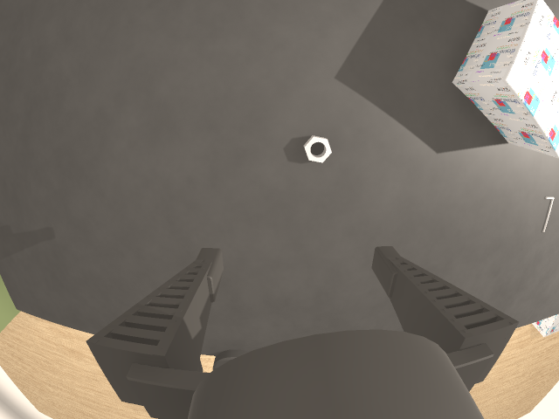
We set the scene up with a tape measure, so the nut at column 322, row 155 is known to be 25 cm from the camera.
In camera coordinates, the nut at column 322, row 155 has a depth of 25 cm.
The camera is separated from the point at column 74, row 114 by 24 cm.
